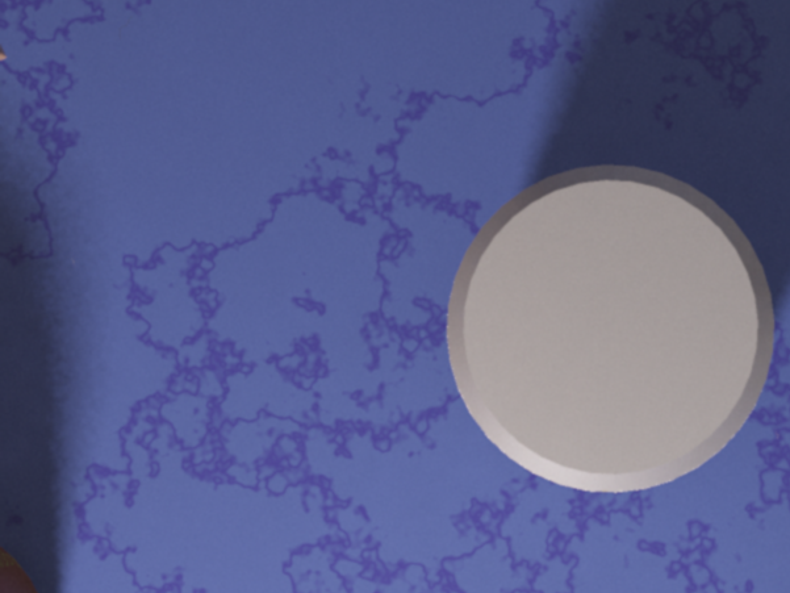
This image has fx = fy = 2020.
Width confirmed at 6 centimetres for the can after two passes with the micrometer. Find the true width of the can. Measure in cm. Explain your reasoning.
Actual span ≈ 6.0 cm, as given
So the width is 6.0 cm.
